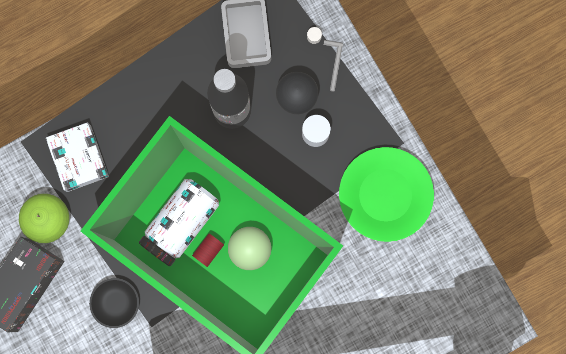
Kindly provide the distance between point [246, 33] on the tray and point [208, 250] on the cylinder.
About 0.35 m
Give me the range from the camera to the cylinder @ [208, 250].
About 1.67 m
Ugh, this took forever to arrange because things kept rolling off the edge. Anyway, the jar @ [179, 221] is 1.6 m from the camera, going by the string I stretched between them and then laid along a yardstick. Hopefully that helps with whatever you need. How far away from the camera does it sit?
1.6 m
